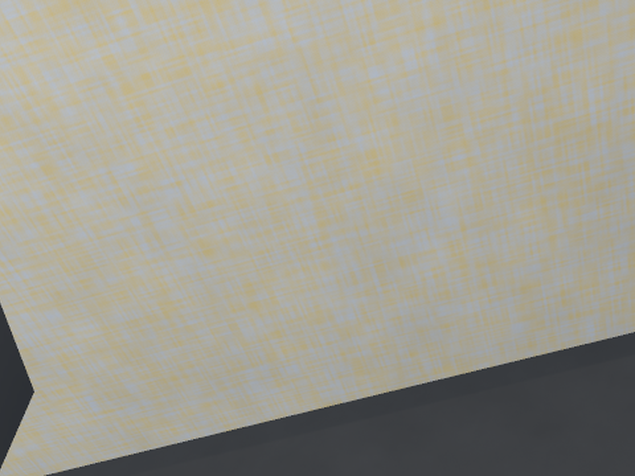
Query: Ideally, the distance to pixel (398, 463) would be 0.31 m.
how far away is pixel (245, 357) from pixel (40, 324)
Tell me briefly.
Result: Around 0.136 m.
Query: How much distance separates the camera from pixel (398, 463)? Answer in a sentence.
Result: Its depth is about 0.582 m.
